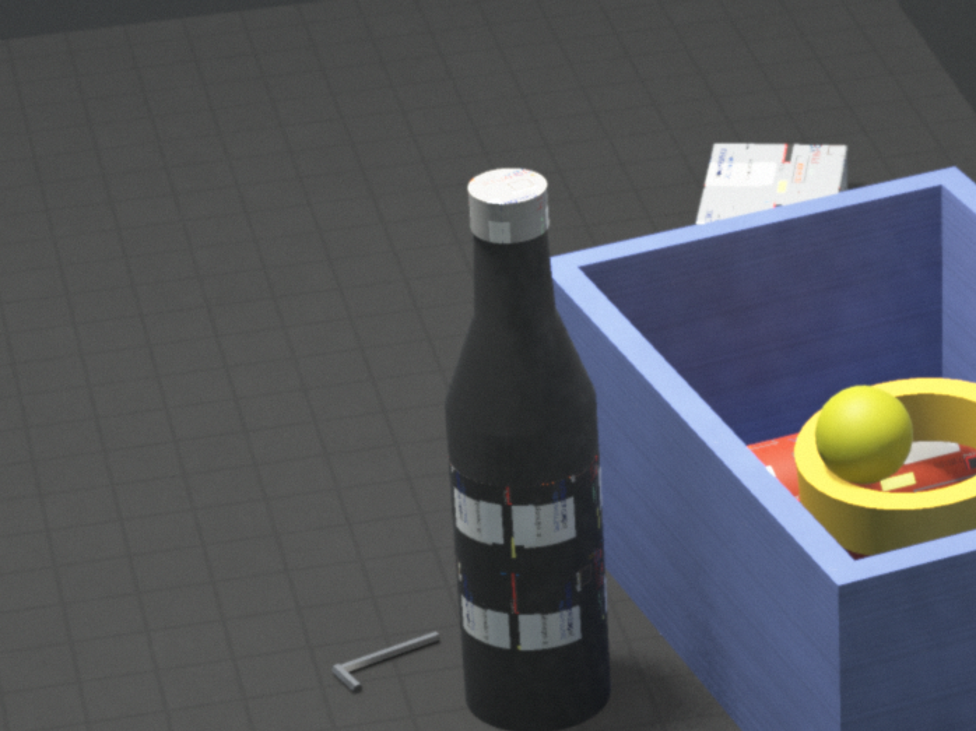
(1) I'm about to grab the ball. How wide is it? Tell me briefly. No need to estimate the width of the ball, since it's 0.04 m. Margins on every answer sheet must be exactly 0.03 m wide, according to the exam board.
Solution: 0.04 m wide.
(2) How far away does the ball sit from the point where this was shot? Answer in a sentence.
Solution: The camera is 1.75 m from the ball.
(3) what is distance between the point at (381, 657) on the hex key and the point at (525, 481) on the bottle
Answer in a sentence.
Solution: It comes to 0.15 m.
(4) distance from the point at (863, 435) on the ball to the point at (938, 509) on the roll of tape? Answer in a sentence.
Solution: I get 0.04 m.
